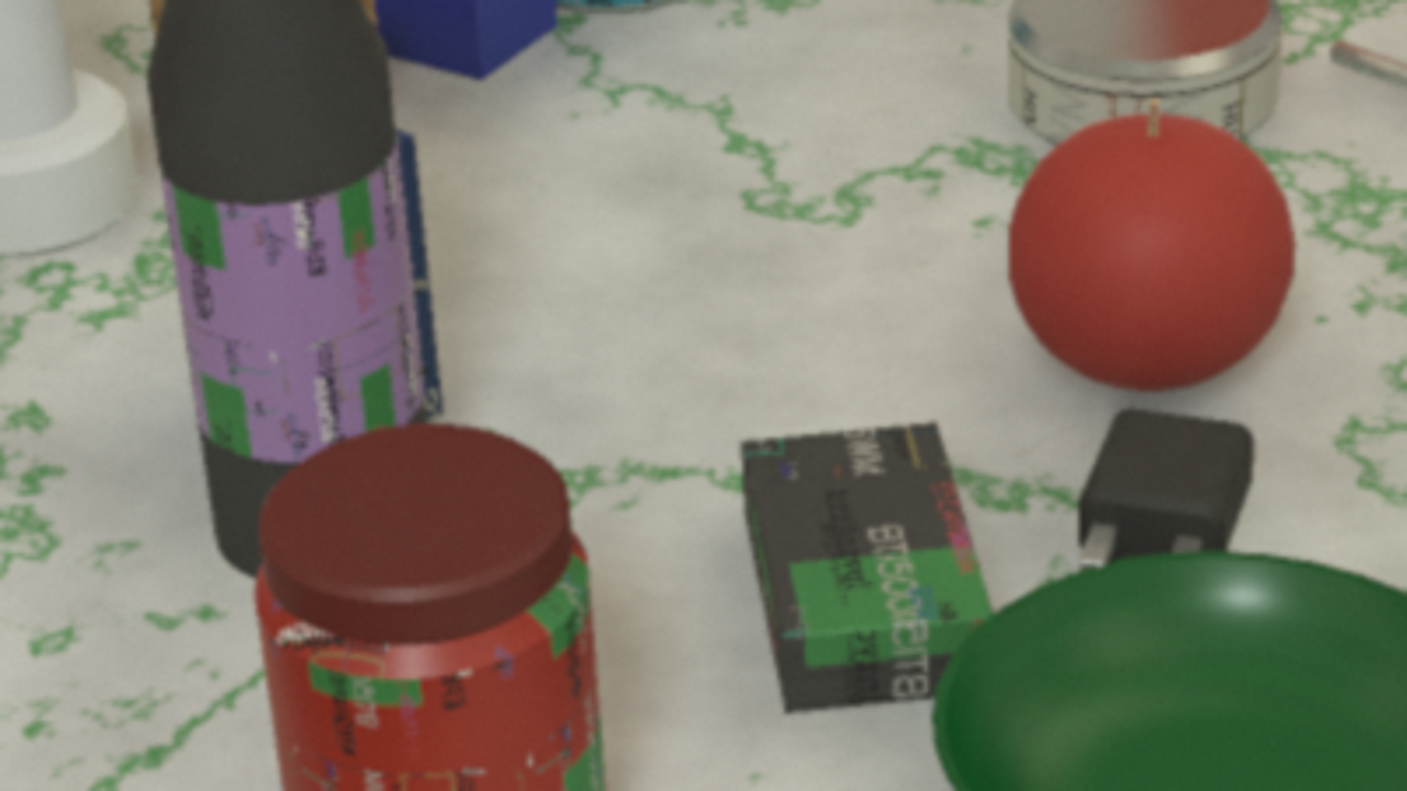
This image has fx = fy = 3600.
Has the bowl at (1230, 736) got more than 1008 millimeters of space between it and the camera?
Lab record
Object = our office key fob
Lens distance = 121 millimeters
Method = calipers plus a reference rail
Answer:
No.
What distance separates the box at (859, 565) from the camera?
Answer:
897 millimeters.
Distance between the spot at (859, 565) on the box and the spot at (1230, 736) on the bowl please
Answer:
102 millimeters.
